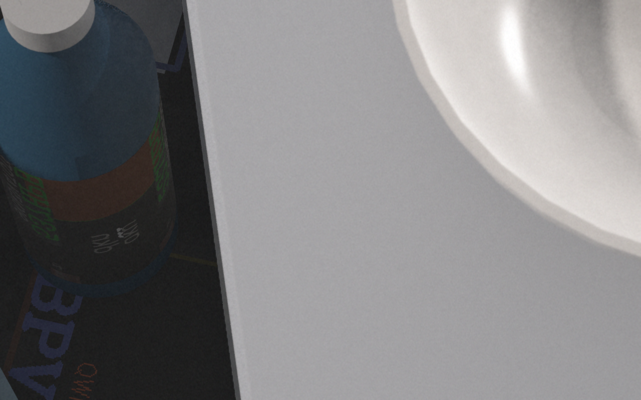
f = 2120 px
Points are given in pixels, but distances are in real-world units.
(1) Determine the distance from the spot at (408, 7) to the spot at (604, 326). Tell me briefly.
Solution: Just about 0.086 metres.
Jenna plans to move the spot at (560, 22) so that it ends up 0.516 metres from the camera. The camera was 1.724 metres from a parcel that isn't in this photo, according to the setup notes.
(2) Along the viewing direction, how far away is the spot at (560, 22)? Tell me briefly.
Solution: The camera is 0.504 metres from the spot at (560, 22).
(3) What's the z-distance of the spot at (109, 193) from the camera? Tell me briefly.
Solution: The depth is 0.765 metres.
